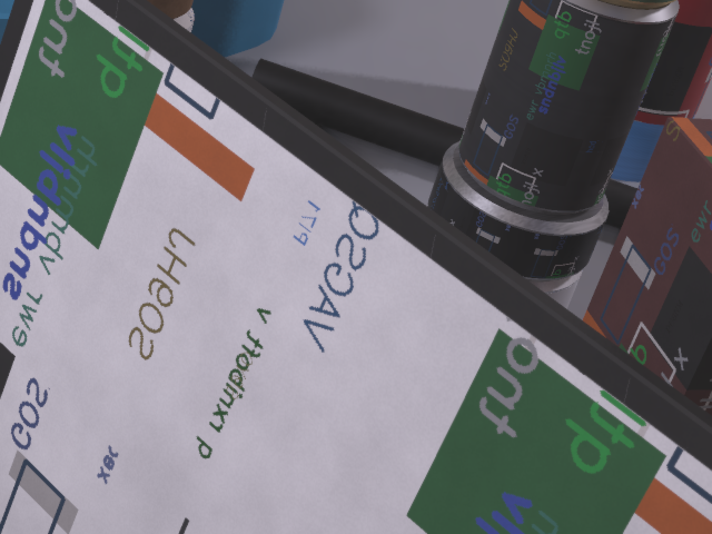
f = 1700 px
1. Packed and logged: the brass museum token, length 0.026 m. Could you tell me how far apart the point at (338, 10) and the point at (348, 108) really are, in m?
0.168 meters.
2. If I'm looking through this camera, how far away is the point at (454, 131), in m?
0.945 meters.
